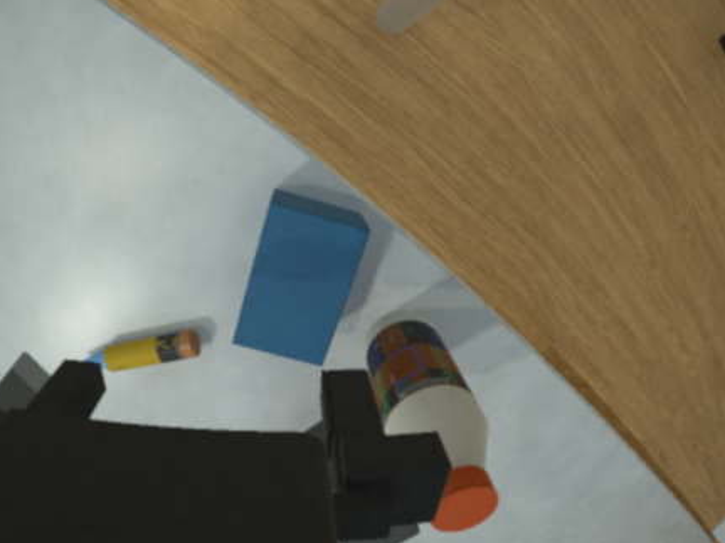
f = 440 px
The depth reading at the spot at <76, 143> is 218 millimeters.
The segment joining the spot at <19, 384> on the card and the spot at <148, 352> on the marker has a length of 144 millimeters.
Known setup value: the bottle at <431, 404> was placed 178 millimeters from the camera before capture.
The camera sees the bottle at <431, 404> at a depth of 178 millimeters.
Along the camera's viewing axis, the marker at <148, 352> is 233 millimeters out.
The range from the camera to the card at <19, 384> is 246 millimeters.
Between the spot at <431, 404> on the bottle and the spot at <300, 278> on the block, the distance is 84 millimeters.
